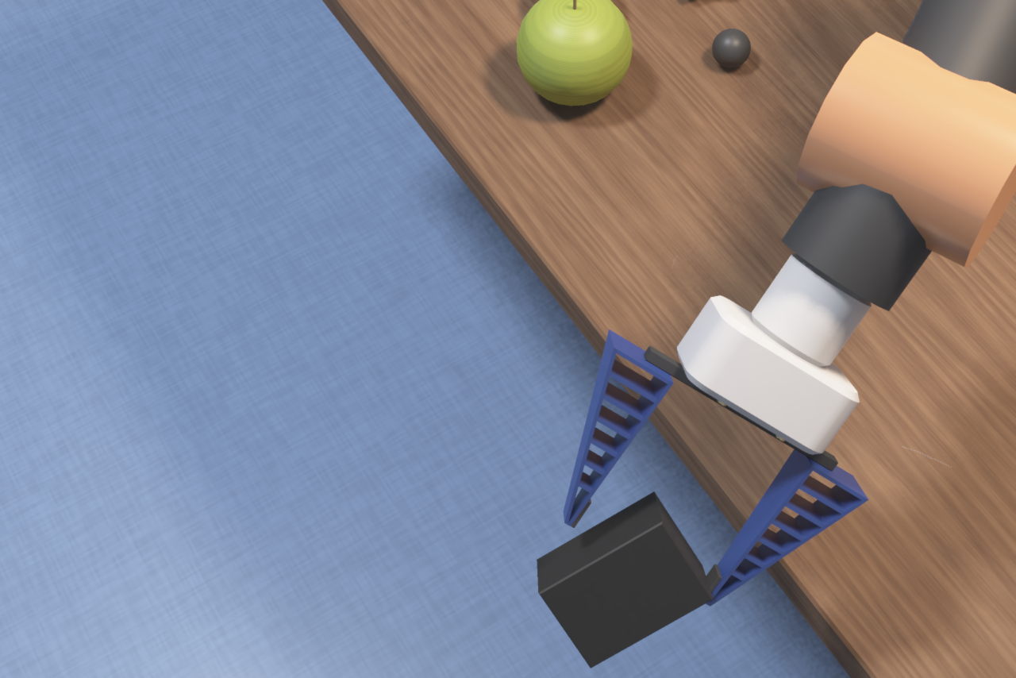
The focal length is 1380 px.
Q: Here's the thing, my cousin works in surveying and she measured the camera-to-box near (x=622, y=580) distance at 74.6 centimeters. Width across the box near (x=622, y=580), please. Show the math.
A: Distance from the camera = 74.6 cm (given)
Edge pixels: (556, 619), (686, 543)
Apparent size = √((686 − 556)² + (619 − 543)²) = 151 px
Real size = distance from the camera × apparent size / focal length = 74.6 × 151 / 1380 = 8.2 cm
